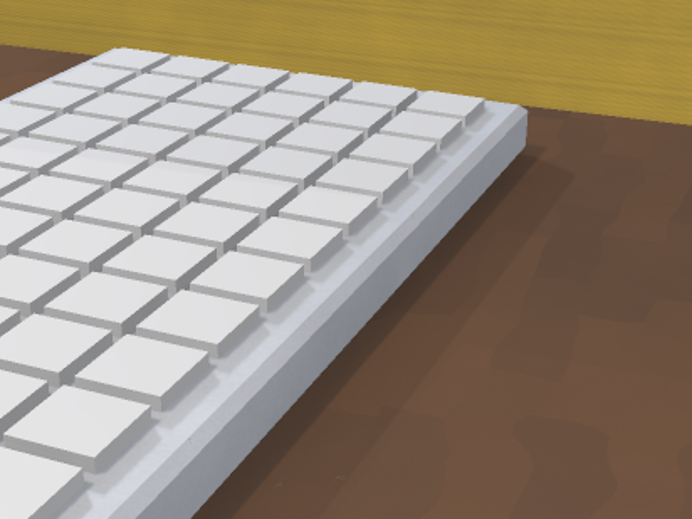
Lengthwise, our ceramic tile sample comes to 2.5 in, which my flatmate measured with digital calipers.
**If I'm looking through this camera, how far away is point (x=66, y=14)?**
28.3 in

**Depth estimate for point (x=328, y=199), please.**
11.2 in

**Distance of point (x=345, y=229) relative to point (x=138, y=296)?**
2 in

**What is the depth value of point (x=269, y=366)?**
8.9 in

